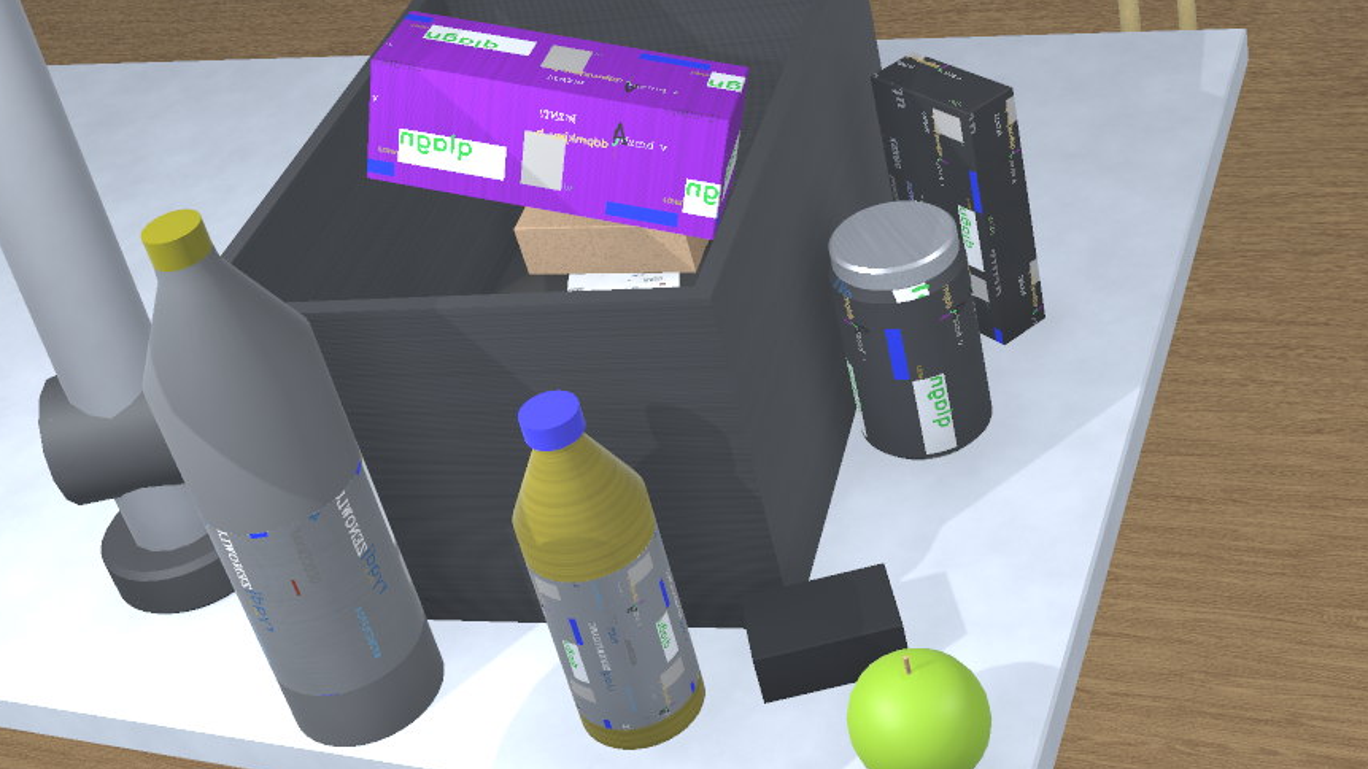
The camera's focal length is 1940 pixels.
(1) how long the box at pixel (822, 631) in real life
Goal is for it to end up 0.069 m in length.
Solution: 0.078 m
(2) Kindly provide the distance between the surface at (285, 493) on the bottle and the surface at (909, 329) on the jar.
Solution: 0.356 m
